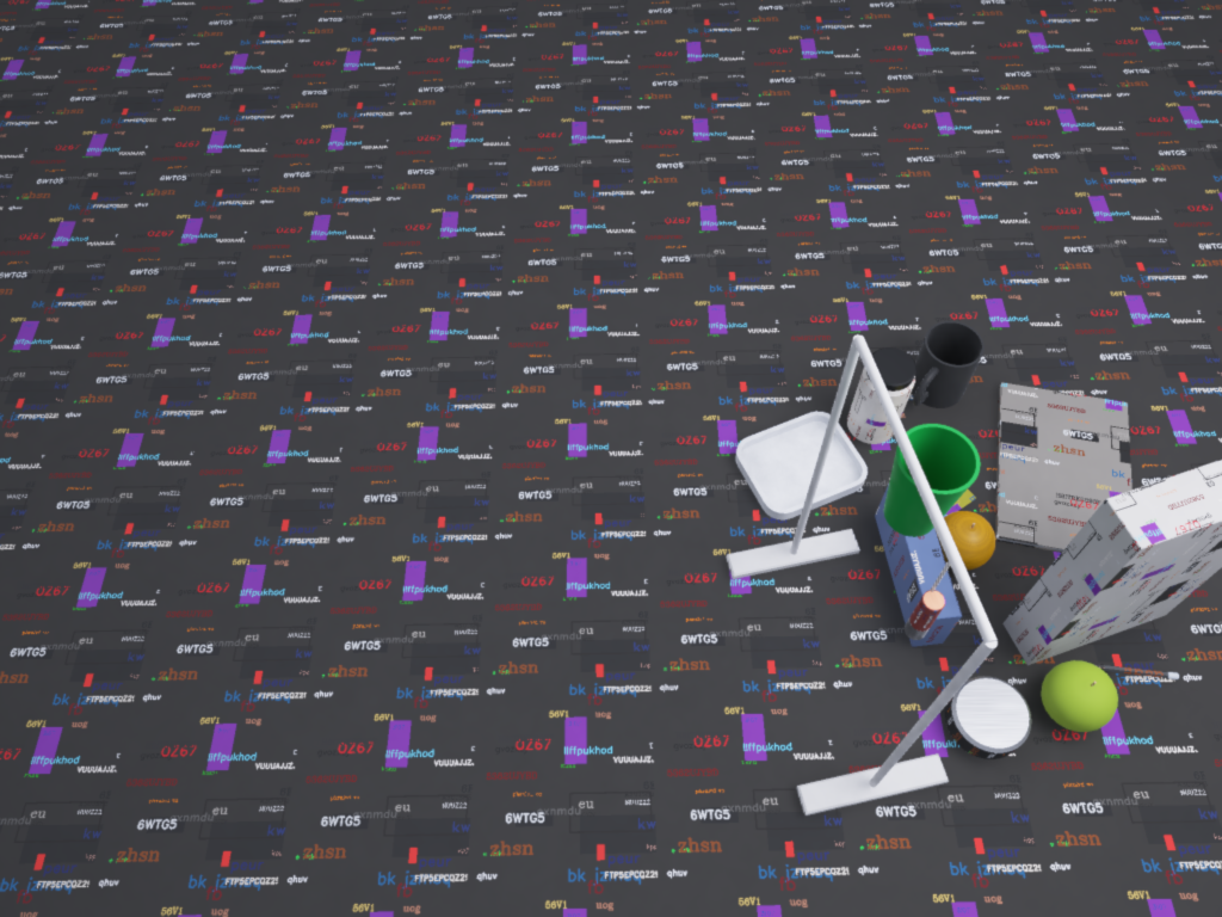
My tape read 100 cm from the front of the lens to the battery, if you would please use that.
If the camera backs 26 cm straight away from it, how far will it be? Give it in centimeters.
That would be 126 cm.

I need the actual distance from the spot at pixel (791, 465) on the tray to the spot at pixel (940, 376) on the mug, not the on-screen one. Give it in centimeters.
The straight-line distance between the spot at pixel (791, 465) on the tray and the spot at pixel (940, 376) on the mug is 27.3 cm.

